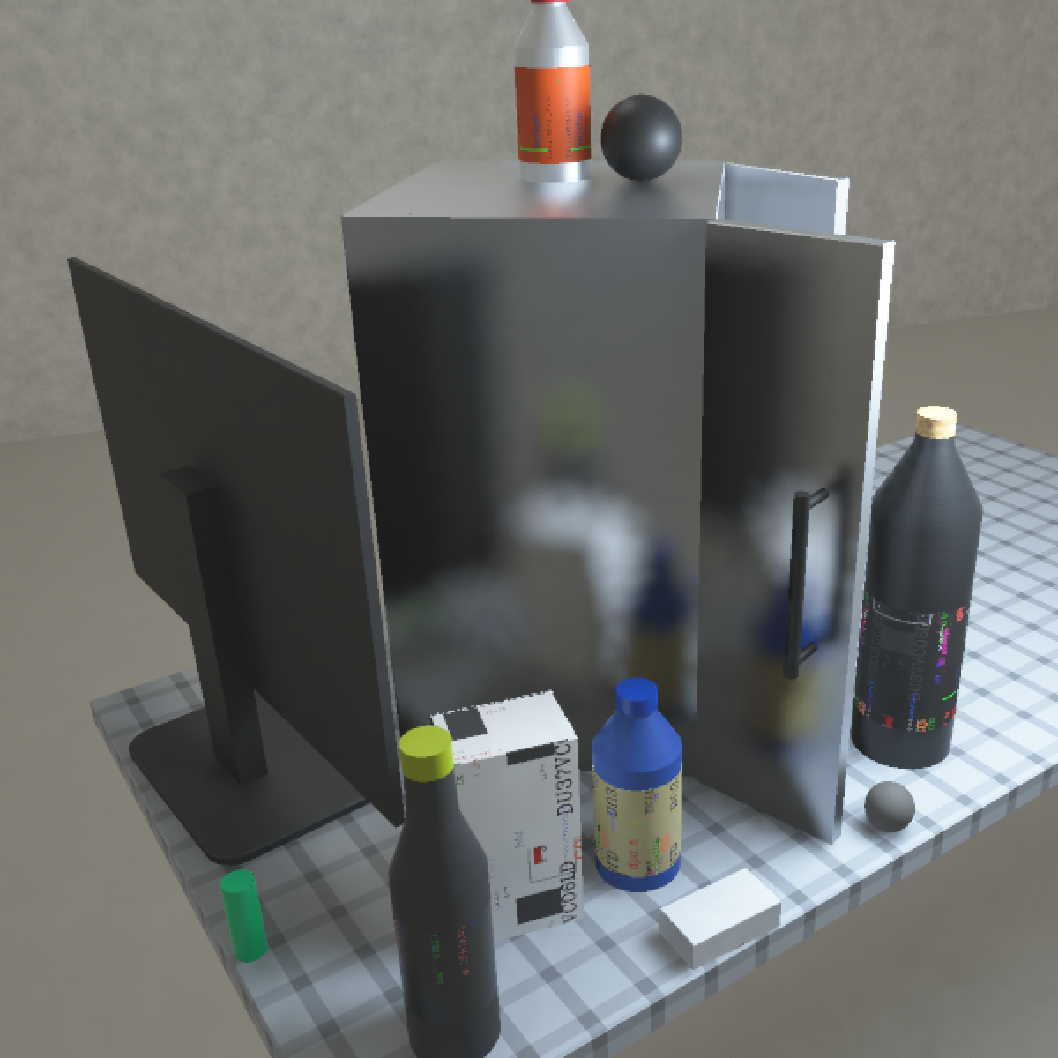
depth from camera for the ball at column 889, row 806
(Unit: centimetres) 90.1 cm
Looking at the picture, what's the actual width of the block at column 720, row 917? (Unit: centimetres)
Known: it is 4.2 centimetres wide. 4.2 cm
